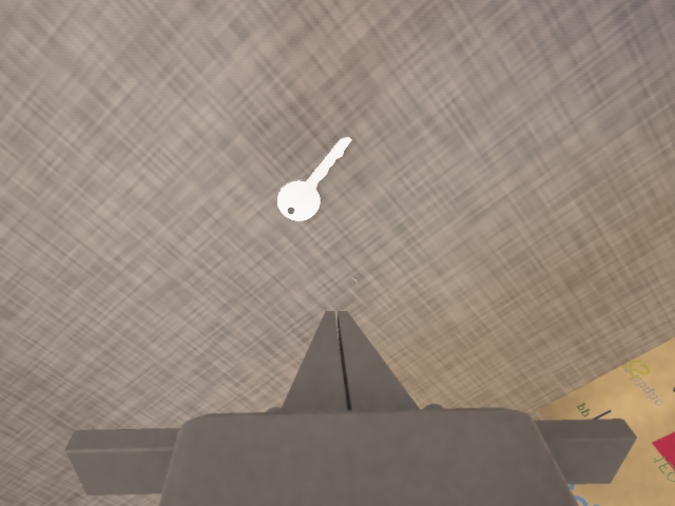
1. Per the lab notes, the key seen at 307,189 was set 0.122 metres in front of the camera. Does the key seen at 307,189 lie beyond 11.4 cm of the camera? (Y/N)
Y.
